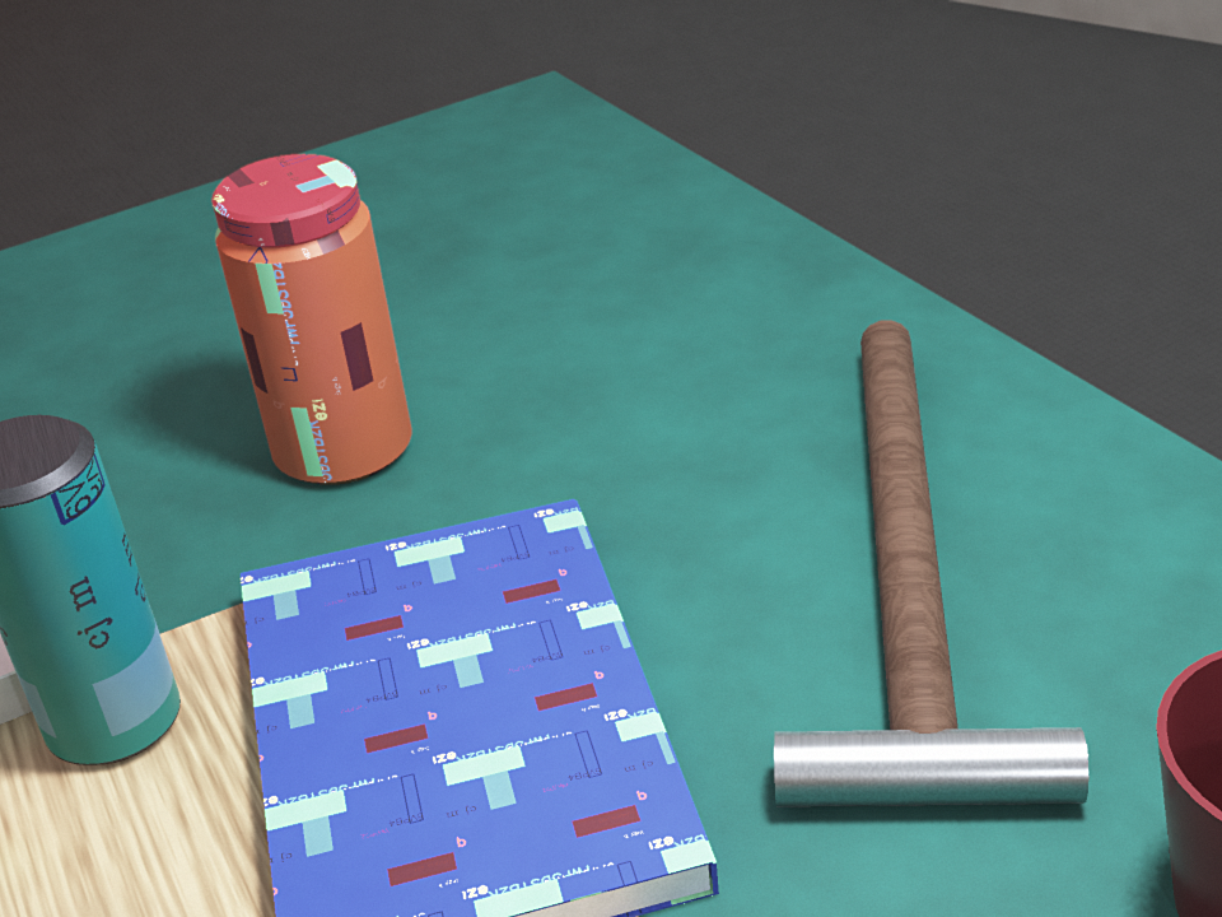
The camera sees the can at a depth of 59 cm.
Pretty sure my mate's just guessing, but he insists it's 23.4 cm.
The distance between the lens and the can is 59 cm.
